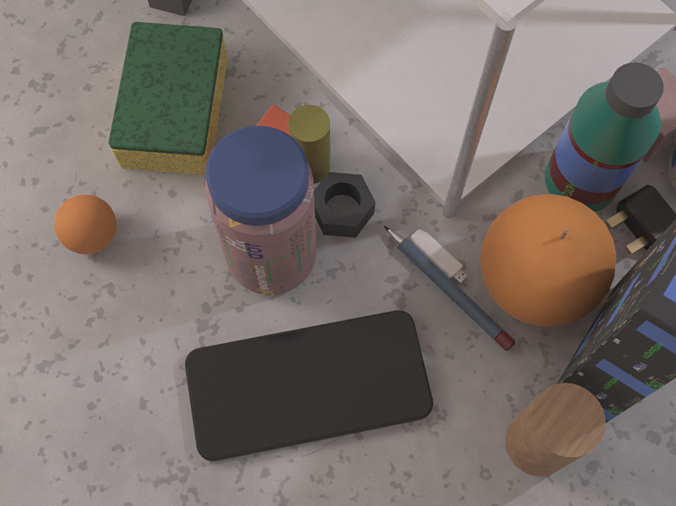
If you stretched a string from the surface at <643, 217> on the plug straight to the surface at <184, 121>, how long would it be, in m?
0.316 m
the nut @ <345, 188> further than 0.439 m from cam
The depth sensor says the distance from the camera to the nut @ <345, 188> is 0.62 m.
Yes
